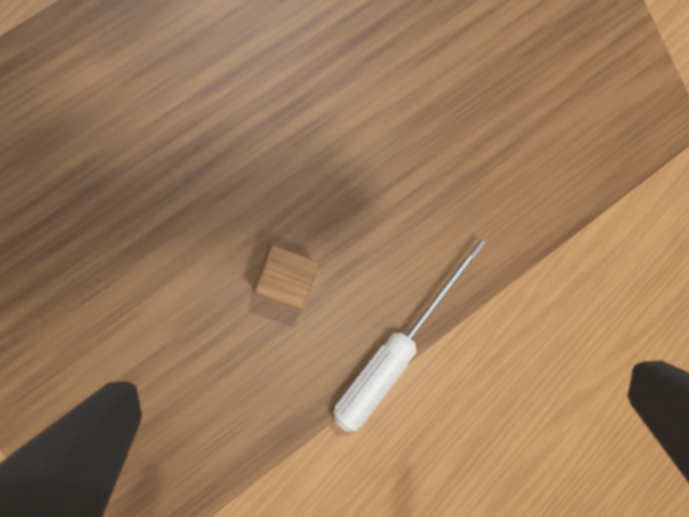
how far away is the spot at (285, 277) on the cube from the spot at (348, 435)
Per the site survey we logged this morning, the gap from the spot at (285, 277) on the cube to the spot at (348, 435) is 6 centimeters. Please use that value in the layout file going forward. 6 centimeters
